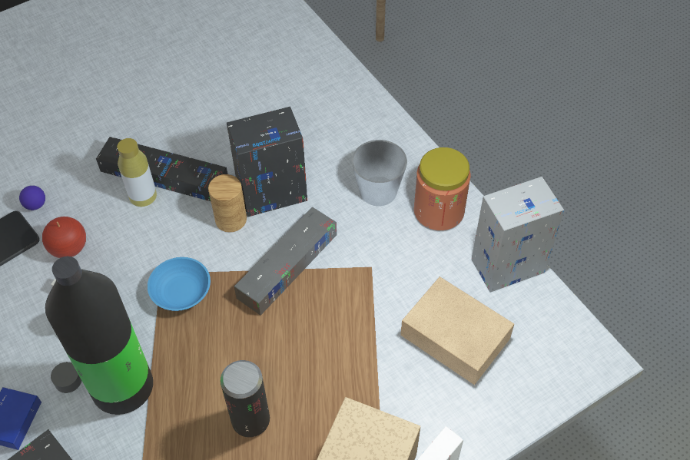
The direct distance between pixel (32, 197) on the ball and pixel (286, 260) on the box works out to 42.2 cm.
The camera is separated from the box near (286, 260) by 138.2 cm.
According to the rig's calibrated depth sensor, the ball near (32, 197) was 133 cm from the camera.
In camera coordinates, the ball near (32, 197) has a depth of 133 cm.
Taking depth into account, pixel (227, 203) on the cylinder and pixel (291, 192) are 10.4 cm apart.
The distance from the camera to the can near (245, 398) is 105.5 cm.
